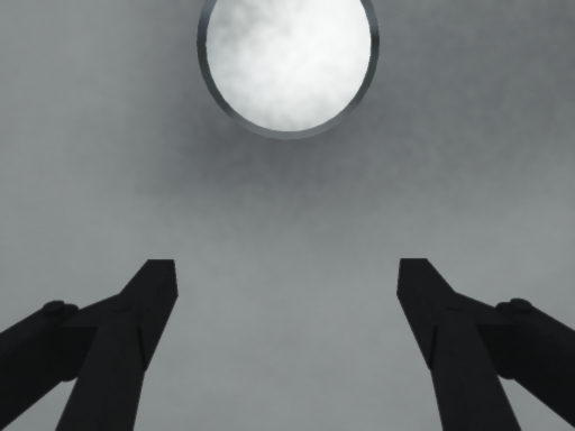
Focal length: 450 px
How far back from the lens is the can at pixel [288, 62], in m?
0.162

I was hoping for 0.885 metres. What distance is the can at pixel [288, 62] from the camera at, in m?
0.162

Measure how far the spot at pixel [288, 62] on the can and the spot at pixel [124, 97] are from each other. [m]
0.16

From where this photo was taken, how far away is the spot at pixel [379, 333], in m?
0.355

